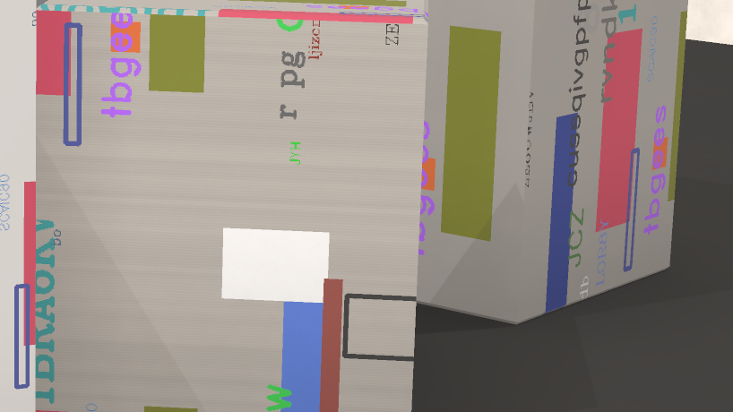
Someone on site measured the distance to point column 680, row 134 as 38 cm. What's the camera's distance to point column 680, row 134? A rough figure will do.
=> 38 cm
